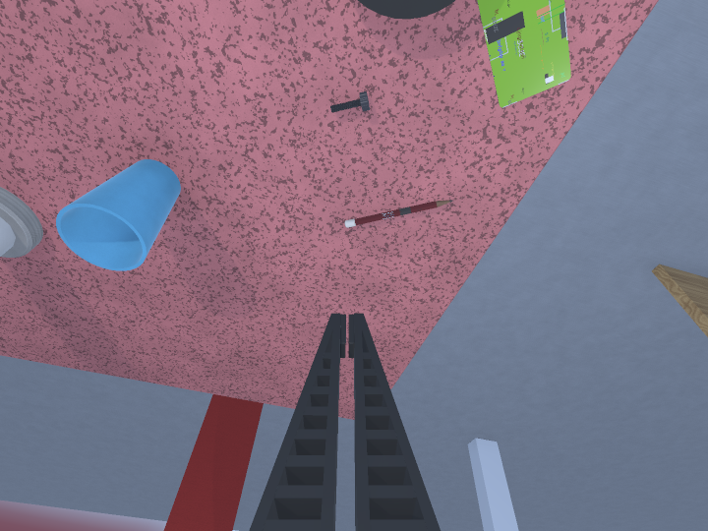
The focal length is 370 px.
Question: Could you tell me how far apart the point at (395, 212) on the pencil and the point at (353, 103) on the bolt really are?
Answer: That's roughly 0.112 m.

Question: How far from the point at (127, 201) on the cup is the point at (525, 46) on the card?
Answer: Around 0.326 m.

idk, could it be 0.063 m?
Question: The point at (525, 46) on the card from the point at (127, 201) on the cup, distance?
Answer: ~0.326 m

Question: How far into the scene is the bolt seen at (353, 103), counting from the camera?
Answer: Looks like 0.298 m.

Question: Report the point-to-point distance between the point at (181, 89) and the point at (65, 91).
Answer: ~0.1 m

